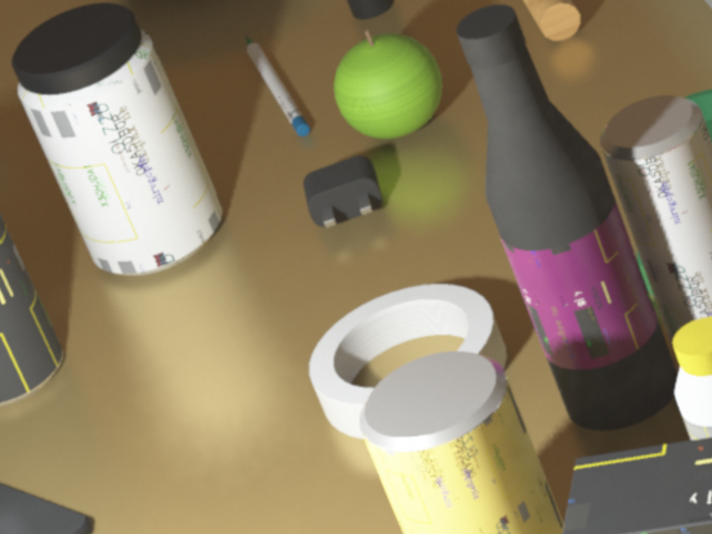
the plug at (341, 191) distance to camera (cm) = 210
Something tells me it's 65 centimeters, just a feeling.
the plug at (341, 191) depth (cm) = 210
